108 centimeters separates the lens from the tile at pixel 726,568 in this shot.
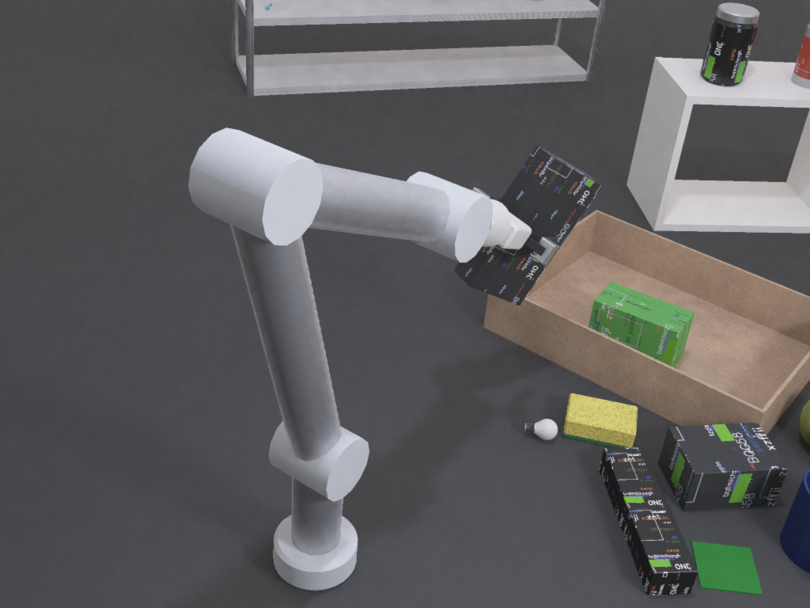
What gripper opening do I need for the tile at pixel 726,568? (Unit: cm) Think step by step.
Distance = 108.0 cm, as given
Endpoints: (696, 564), (756, 571)
Size in the image = √((756 − 696)² + (571 − 564)²) = 60 px
Focal length ≈ 1010 px
Actual size = distance × size in the image / focal length = 108.0 × 60 / 1010 = 6.4 cm
